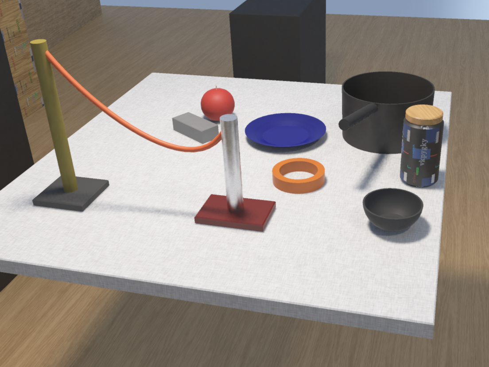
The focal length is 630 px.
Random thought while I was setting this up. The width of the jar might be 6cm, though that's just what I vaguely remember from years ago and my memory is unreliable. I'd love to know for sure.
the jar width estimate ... 7cm
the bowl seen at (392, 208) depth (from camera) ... 112cm
